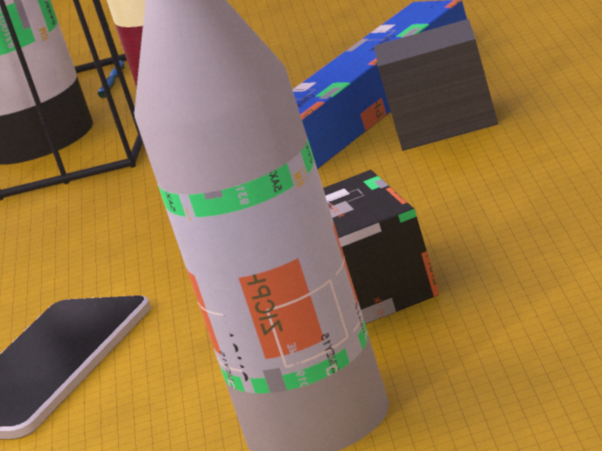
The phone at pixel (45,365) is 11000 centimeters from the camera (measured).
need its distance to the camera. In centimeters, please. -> About 121.3 centimeters, going by the photo. Is 11000 centimeters a typo?
